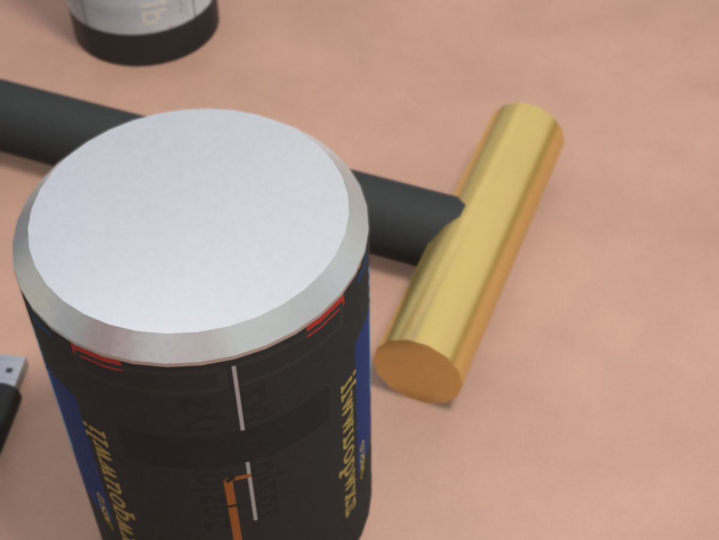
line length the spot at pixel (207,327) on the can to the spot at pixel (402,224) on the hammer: 151 millimeters
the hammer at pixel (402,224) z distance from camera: 370 millimeters
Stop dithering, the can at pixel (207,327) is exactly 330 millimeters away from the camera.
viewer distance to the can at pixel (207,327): 330 millimeters
